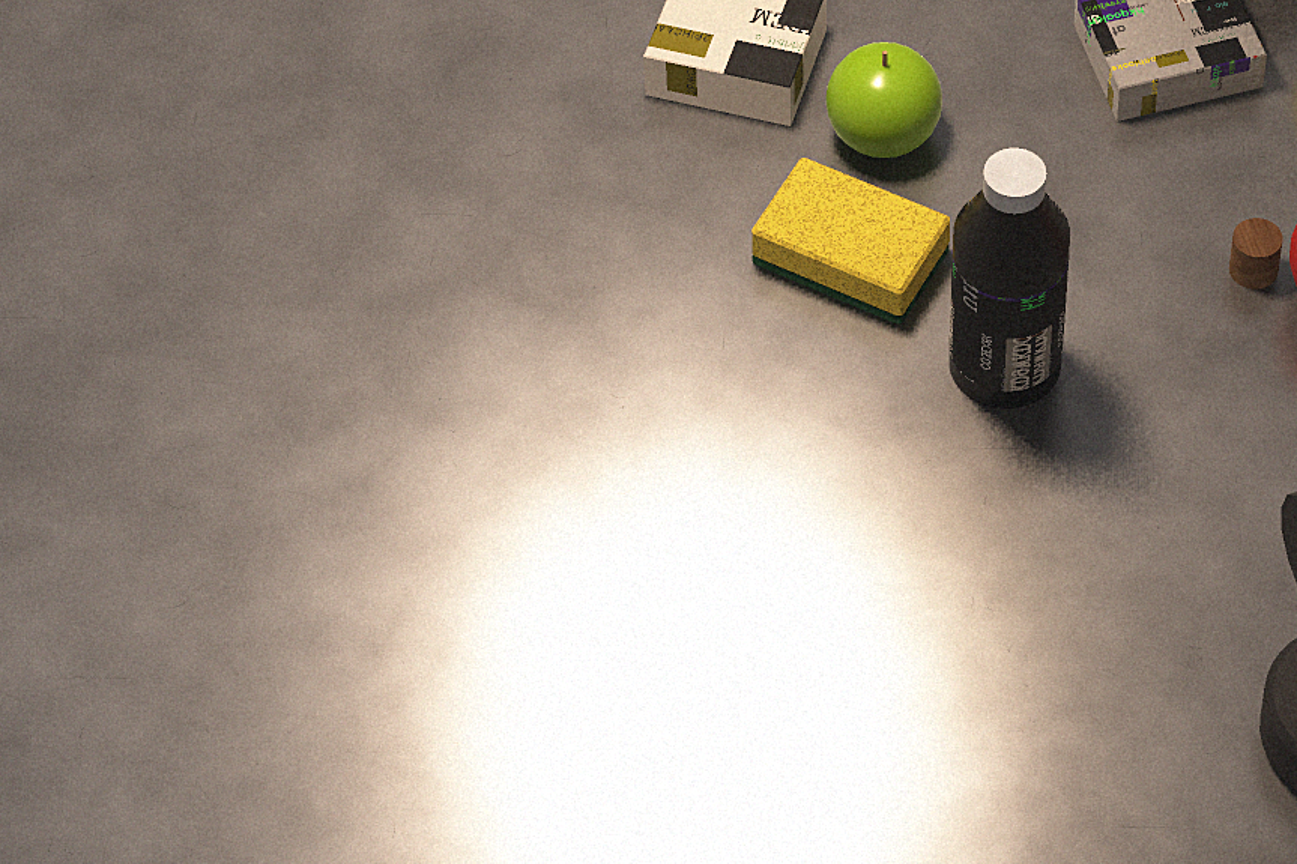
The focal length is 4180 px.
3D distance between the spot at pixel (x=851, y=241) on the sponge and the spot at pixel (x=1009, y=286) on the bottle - 13 centimetres
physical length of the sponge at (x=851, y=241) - 9 centimetres
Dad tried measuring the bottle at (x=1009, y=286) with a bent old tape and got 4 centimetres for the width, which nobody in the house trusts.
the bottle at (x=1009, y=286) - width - 6 centimetres
